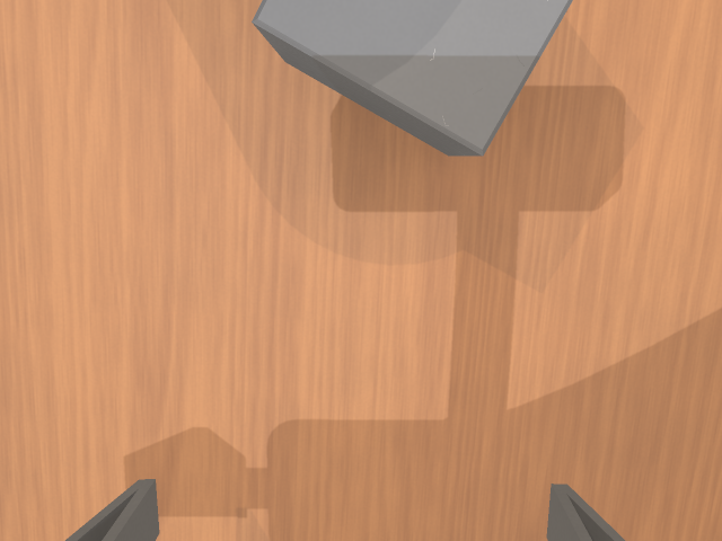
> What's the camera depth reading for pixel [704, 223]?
Roughly 160 mm from the viewpoint.
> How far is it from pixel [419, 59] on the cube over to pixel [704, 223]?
Just about 103 mm.
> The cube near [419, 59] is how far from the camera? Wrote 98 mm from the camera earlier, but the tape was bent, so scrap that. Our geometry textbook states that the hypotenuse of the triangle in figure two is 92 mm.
107 mm from the camera.
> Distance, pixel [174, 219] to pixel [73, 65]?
It's about 45 mm.
